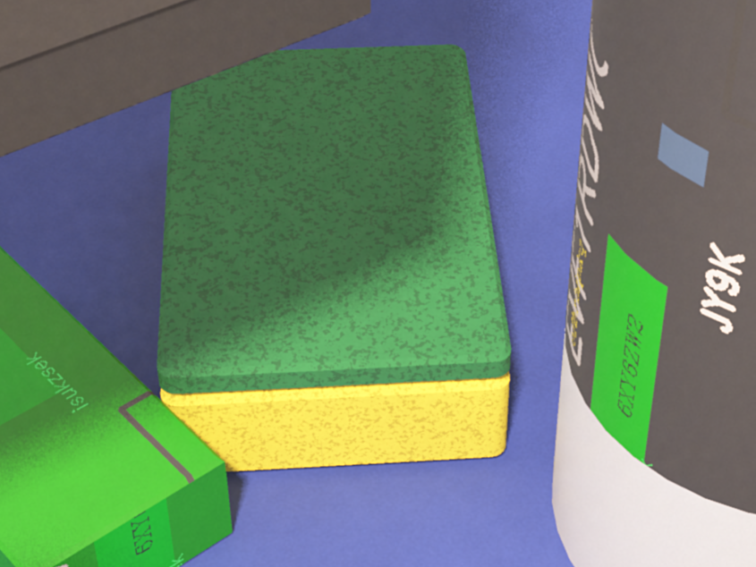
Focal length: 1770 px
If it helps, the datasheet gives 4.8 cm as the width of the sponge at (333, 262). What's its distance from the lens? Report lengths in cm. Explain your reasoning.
Physical size ~ 4.8 cm (your figure)
Endpoints: (162, 265), (495, 247)
Size in the image = sqrt((495 - 162)**2 + (265 - 247)**2) = 333 px
Depth = focal length * physical size / size in the image = 1770 * 4.8 / 333 = 25.5 cm
